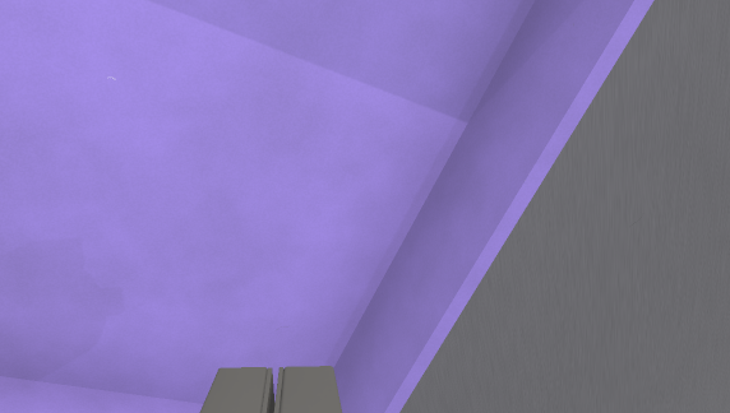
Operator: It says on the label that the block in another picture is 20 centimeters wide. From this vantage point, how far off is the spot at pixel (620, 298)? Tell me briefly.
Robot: Maybe 36.6 centimeters.
